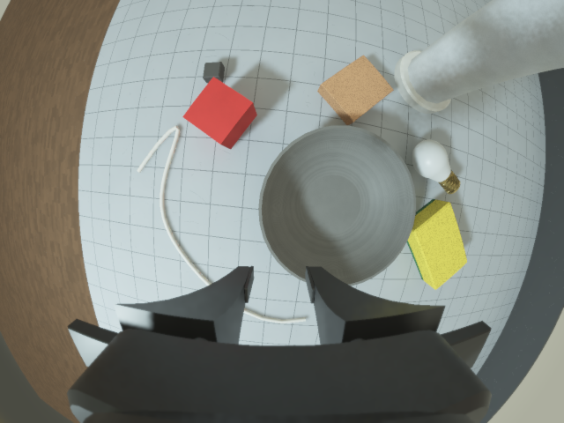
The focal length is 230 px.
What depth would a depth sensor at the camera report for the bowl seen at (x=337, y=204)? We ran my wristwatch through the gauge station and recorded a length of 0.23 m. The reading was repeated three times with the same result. Roughly 0.269 m.
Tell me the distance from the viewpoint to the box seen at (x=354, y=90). Roughly 0.226 m.
